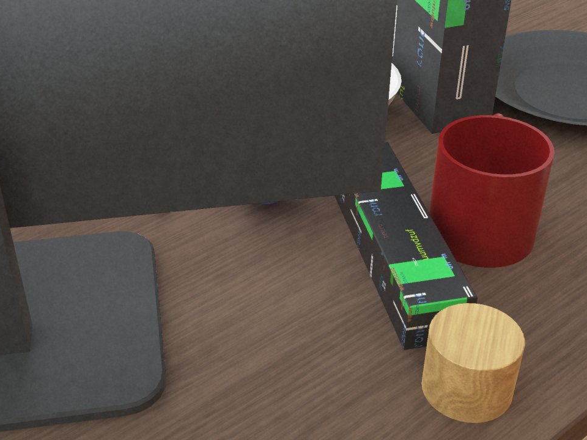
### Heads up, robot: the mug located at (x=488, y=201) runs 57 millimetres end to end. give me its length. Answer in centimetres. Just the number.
5.7

